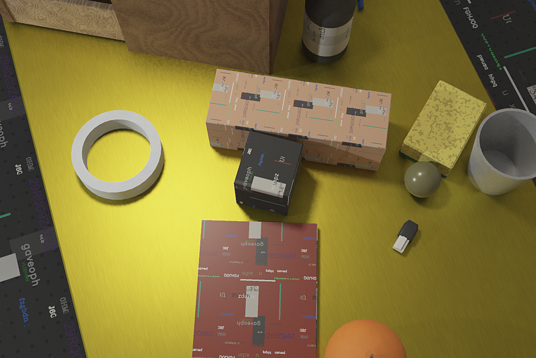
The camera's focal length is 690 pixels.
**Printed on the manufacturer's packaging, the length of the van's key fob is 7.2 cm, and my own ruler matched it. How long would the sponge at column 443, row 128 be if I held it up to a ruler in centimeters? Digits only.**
9.4

